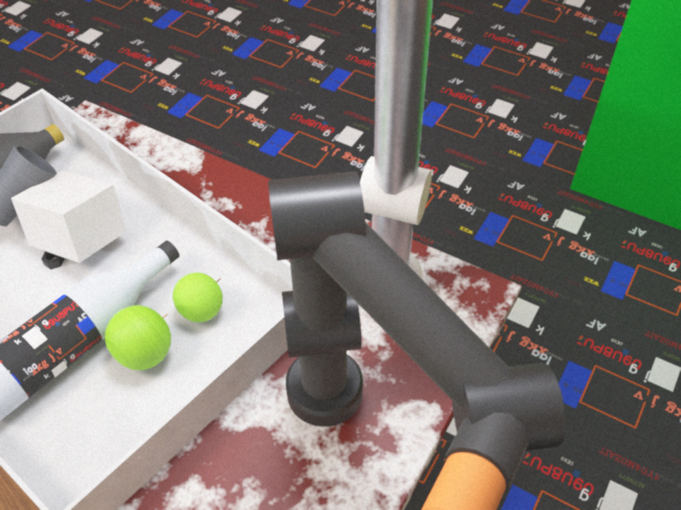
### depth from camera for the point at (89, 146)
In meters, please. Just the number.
1.194

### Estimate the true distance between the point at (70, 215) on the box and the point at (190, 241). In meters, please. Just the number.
0.176

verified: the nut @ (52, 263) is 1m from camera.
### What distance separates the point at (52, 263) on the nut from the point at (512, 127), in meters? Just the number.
1.415

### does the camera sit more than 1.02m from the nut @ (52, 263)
no

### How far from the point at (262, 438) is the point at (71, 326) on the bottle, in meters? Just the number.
0.258

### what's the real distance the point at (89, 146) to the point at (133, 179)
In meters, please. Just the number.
0.105

